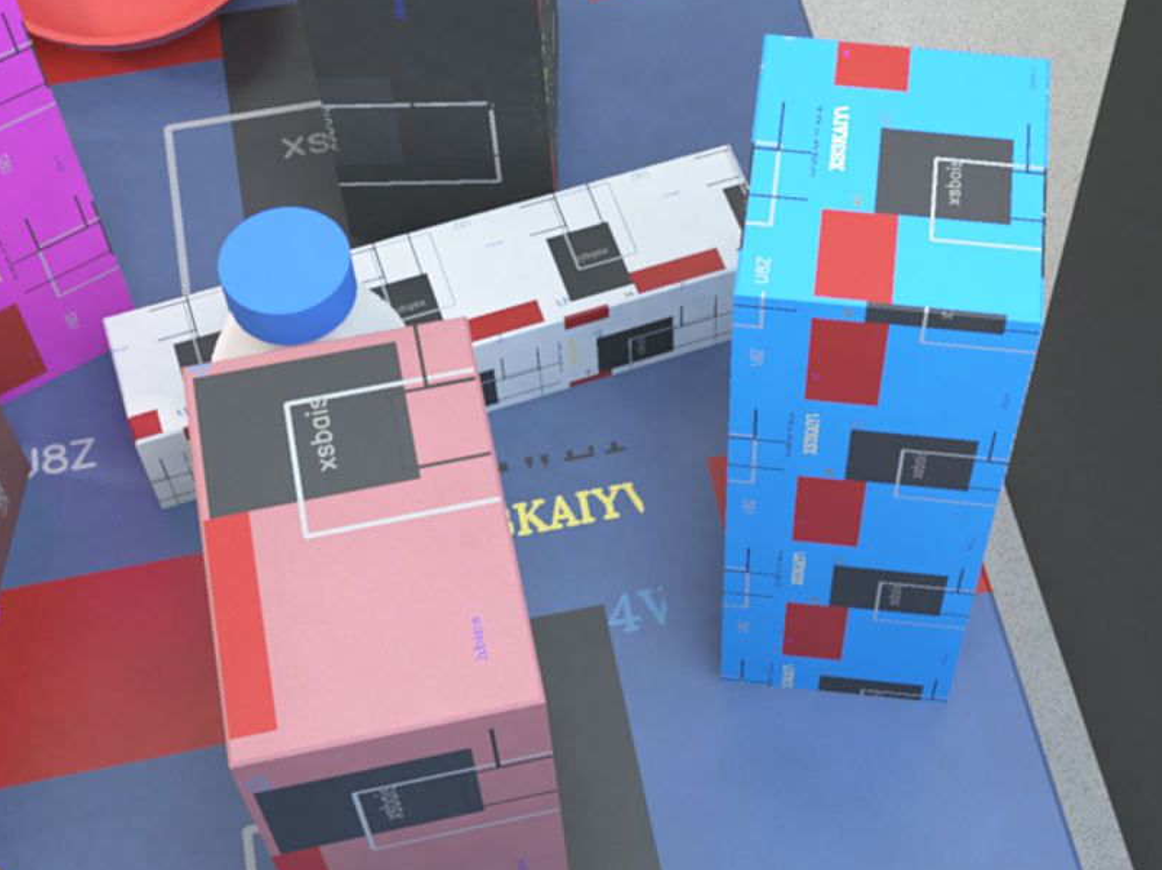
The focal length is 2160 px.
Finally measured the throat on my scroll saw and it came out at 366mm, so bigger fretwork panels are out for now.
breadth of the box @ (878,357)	62mm
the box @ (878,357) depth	449mm
